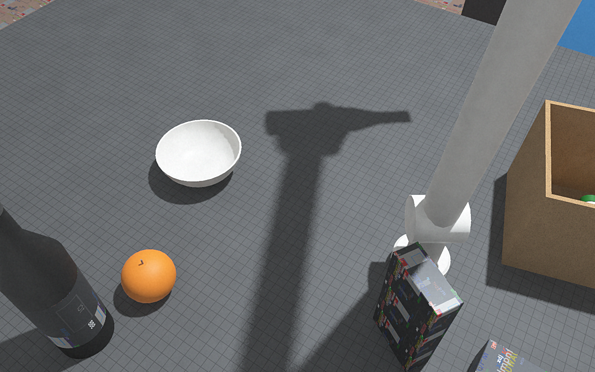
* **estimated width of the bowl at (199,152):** 145 millimeters
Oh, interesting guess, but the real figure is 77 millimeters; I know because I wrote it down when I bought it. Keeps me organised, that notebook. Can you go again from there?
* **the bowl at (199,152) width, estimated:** 77 millimeters
